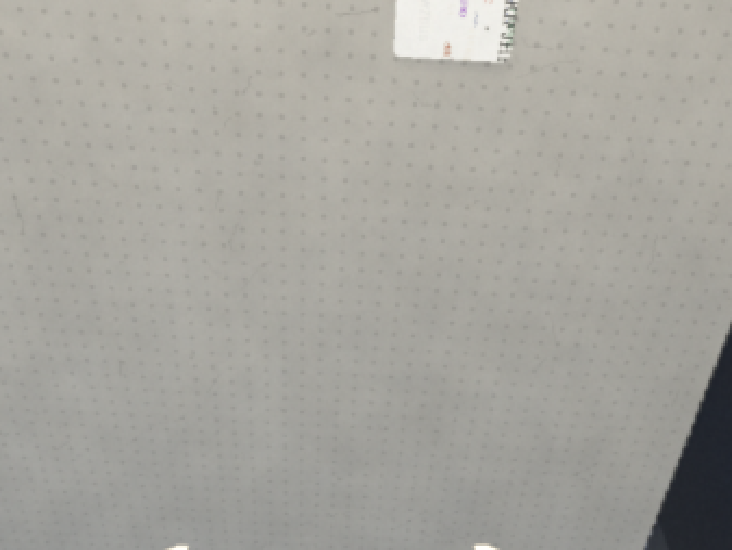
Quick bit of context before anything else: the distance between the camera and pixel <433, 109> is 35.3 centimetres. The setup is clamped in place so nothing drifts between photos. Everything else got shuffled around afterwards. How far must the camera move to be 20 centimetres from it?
That comes to 15.3 centimetres.
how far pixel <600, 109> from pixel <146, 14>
I get 19.4 centimetres.
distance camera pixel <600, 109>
The depth is 35.1 centimetres.
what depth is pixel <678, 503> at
117.1 centimetres from the camera.
